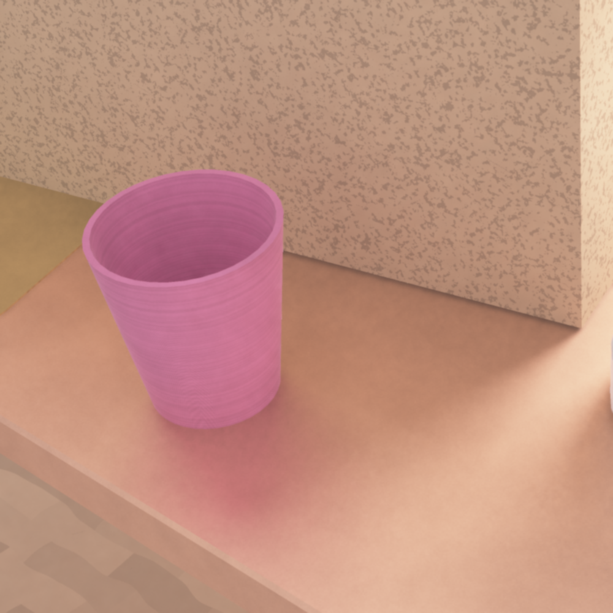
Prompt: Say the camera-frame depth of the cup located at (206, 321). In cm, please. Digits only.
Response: 59

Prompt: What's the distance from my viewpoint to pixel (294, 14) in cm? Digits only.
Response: 64

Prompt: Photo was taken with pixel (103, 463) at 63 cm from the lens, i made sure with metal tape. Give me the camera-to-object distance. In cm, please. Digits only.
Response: 63

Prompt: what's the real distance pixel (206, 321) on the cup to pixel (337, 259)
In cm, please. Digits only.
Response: 14

